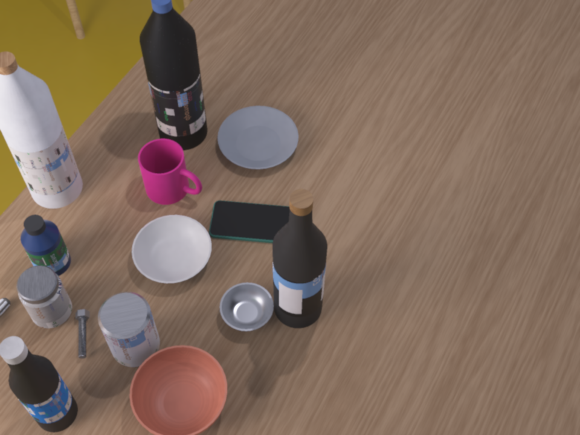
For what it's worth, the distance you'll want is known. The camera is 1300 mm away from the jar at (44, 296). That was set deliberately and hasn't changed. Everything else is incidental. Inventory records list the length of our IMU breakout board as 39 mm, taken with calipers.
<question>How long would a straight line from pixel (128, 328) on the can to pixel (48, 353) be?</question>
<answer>approx. 201 mm</answer>
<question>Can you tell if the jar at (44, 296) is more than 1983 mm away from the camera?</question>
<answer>no</answer>
